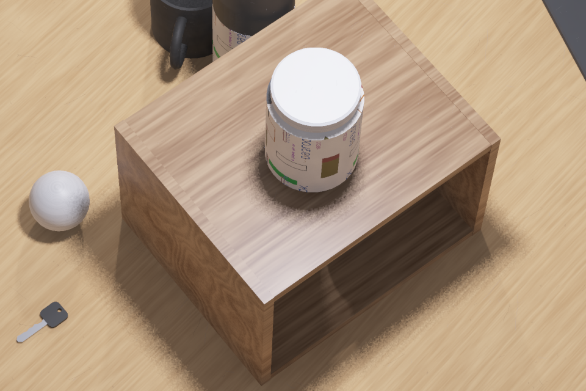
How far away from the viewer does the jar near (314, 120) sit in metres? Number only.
1.9
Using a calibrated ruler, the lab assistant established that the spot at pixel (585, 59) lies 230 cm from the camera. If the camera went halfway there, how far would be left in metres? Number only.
1.15
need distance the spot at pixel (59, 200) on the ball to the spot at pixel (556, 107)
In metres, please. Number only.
0.5
